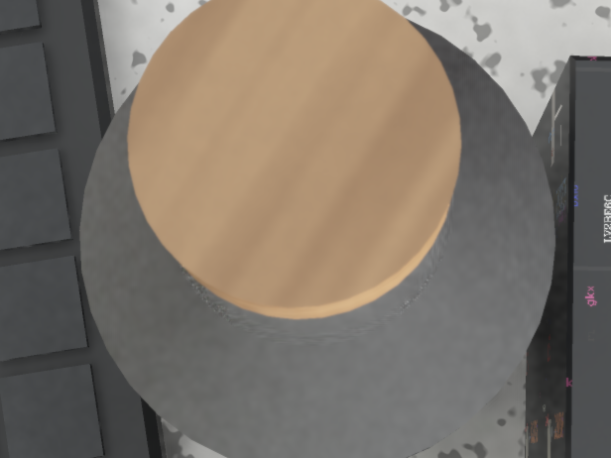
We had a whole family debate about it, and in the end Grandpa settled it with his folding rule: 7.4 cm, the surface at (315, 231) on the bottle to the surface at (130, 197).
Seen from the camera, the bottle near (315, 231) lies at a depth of 22.9 cm.
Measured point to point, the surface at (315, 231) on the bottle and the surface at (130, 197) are 7.4 cm apart.
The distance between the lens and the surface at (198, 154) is 23 cm.
